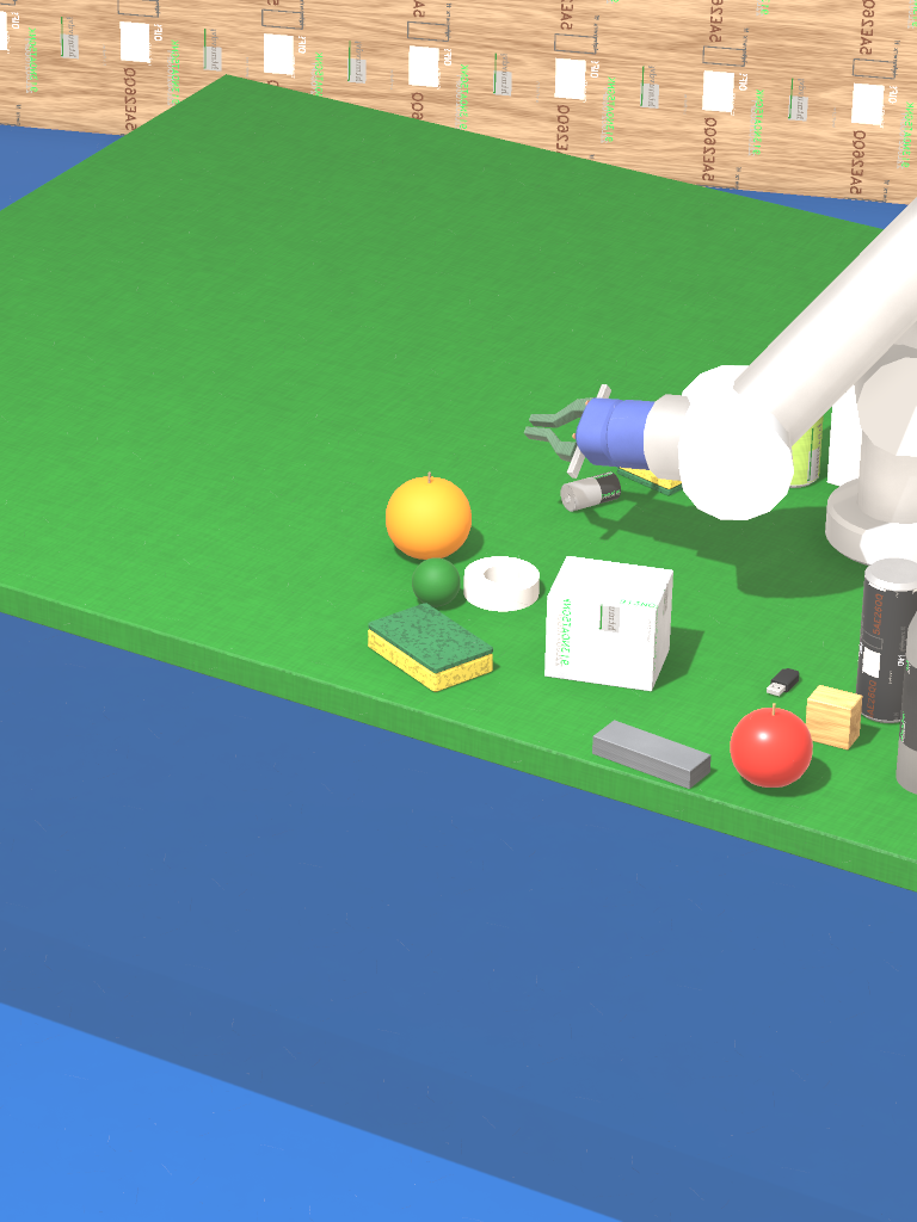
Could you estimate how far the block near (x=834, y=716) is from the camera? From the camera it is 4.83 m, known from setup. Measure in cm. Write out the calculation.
Depth = 483.0 cm (your figure)
Answer: 483.0 cm
